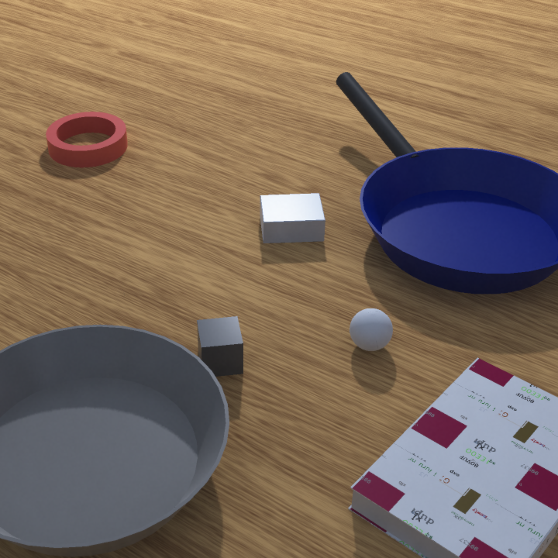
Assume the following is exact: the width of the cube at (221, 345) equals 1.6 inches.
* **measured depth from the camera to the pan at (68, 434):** 31.4 inches.
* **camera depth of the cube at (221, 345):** 32.7 inches.
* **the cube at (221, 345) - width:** 1.6 inches.
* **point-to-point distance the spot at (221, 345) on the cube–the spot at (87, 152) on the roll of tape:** 16.5 inches.
